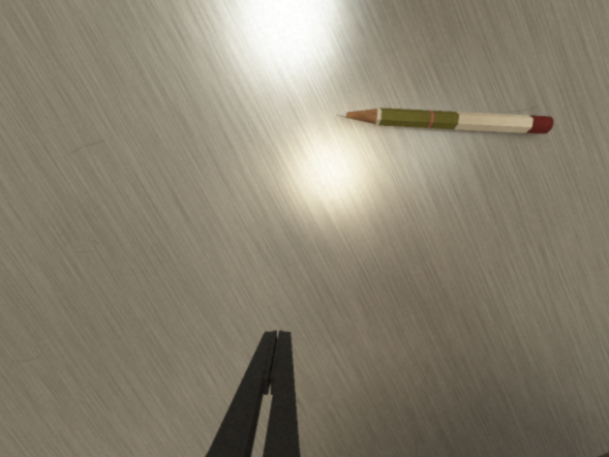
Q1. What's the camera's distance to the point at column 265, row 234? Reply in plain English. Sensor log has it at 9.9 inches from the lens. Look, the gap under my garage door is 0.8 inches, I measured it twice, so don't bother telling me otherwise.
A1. That's given as 9.9 inches.

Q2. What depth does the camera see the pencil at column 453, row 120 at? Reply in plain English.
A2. The camera is 8.7 inches from the pencil at column 453, row 120.

